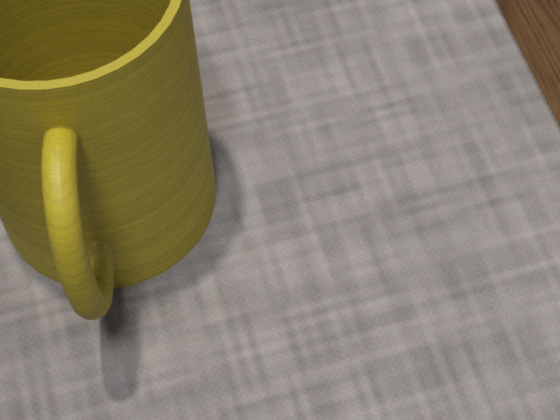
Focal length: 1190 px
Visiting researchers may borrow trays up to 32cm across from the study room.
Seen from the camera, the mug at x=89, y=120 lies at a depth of 34cm.
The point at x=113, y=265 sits 41cm from the camera.
